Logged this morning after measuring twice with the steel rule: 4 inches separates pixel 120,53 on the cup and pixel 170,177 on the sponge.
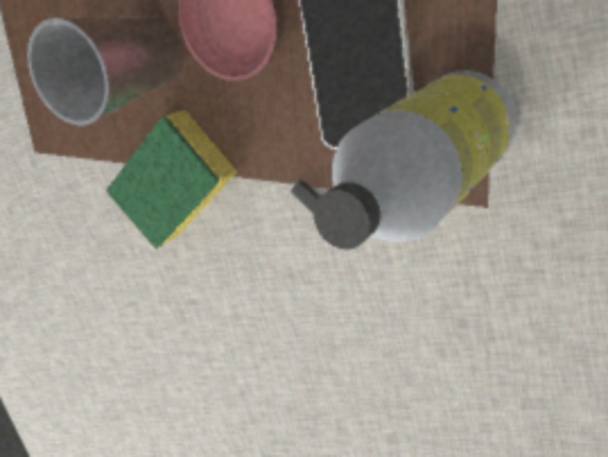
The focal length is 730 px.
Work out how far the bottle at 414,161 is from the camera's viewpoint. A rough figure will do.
The camera sees the bottle at 414,161 at a depth of 13 inches.

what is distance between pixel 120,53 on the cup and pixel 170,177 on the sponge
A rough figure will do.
Taking depth into account, pixel 120,53 on the cup and pixel 170,177 on the sponge are 4 inches apart.

